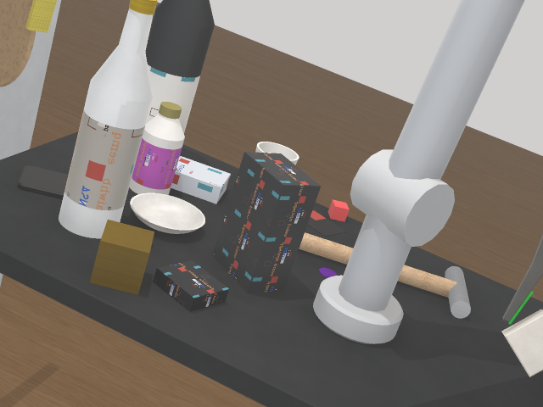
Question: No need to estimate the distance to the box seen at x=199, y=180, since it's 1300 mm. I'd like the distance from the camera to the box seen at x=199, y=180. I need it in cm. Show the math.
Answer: Depth = 130.0 cm (given)
So the depth is 130.0 cm.
